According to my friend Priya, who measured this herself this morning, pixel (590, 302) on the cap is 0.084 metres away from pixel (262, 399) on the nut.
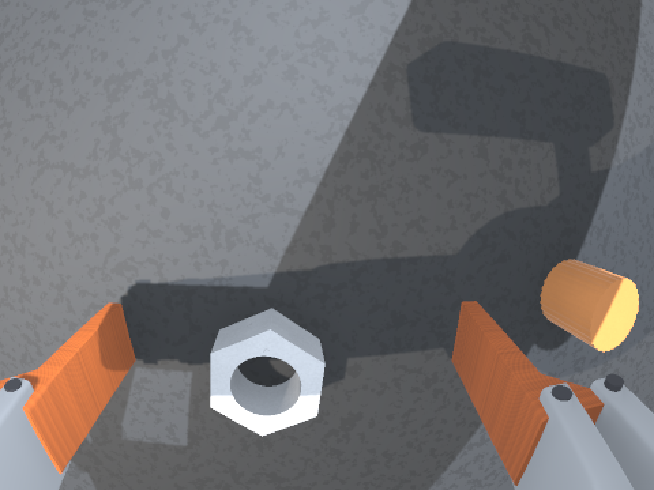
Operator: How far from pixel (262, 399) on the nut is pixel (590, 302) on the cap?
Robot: 0.084 metres.
